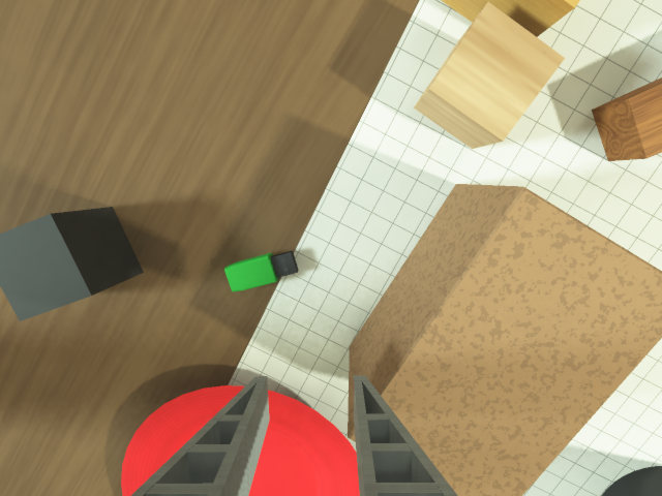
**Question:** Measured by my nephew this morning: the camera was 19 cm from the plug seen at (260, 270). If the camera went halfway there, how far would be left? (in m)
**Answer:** 0.095 m

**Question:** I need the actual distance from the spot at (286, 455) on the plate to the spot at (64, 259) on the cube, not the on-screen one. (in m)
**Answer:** 0.17 m

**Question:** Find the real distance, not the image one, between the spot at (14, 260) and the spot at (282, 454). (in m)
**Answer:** 0.182 m

